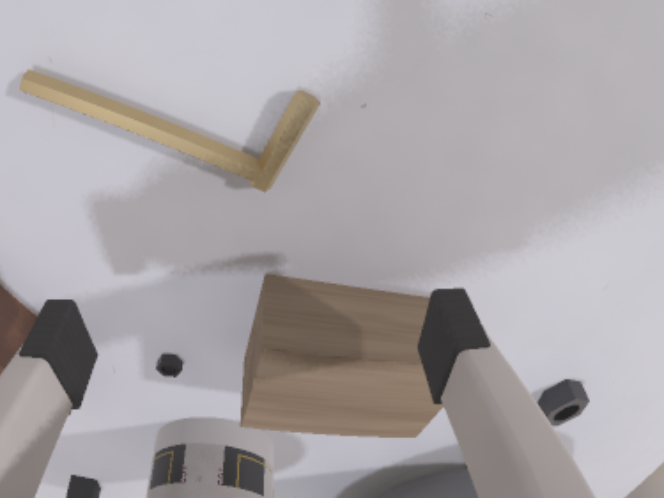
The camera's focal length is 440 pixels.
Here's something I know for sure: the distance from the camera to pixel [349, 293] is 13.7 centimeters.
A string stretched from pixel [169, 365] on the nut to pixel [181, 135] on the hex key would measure 9.7 centimeters.
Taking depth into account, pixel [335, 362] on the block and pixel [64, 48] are 10.6 centimeters apart.
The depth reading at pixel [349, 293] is 13.7 centimeters.
